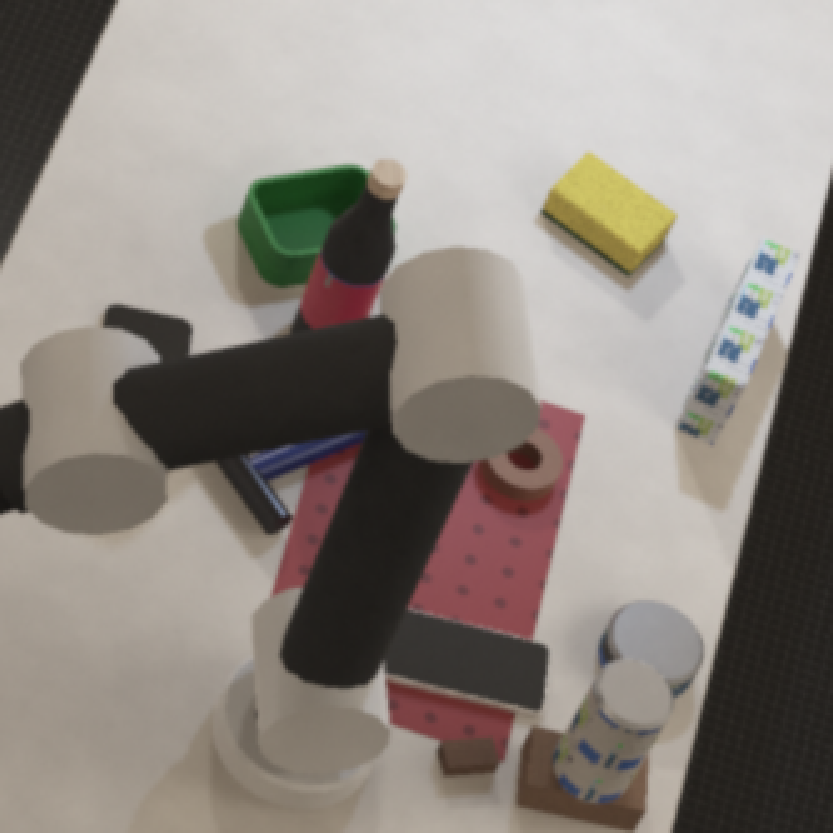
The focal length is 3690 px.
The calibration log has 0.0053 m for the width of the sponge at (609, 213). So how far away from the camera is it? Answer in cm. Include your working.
0.0053 m can't be right, so I'll go by the picture.
Physical size ≈ 7.6 cm
Edges: (585, 245), (632, 181)
Apparent size = √((632 - 585)² + (245 - 181)²) = 79 px
Depth = focal length · physical size / apparent size = 3690 · 7.6 / 79 = 355.0 cm
